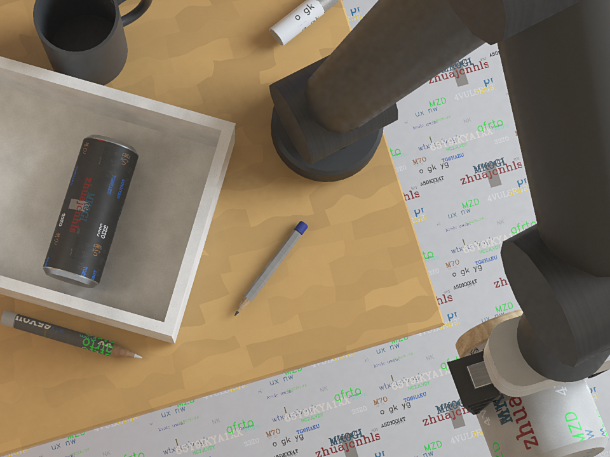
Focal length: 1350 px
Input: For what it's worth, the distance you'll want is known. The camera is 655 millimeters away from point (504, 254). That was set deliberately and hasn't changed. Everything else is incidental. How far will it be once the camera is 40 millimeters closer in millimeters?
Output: 615 millimeters.
